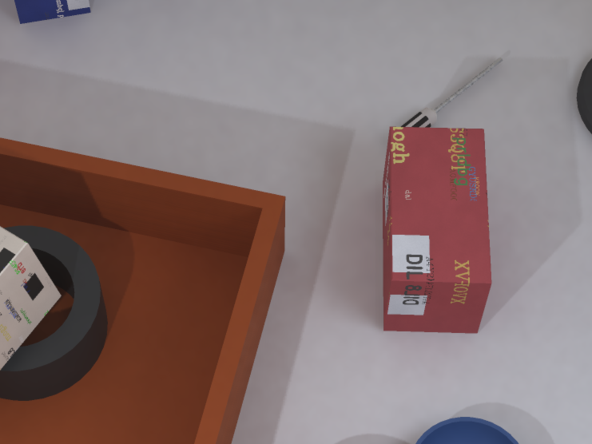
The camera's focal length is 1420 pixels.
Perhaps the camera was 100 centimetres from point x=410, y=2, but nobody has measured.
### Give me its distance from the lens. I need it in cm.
114.2

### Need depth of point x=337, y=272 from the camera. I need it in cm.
101.5

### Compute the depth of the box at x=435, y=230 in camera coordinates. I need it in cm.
94.7

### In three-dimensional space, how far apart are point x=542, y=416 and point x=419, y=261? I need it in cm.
13.8

